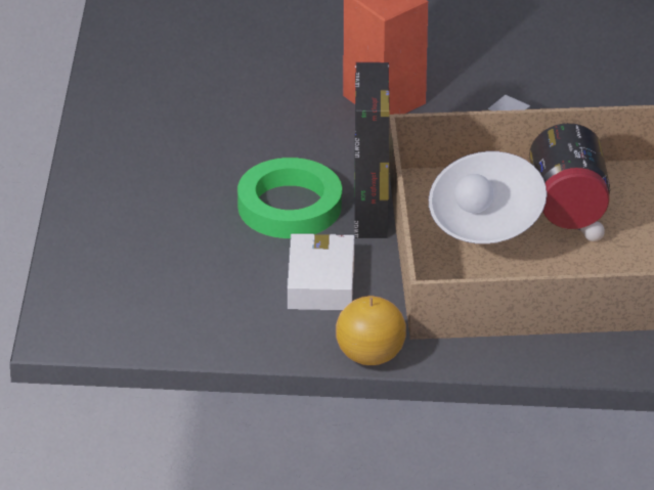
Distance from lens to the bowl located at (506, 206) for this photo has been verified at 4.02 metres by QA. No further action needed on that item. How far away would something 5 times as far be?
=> 20.1 metres
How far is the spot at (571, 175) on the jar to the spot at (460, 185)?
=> about 0.12 metres
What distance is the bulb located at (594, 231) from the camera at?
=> about 4.03 metres
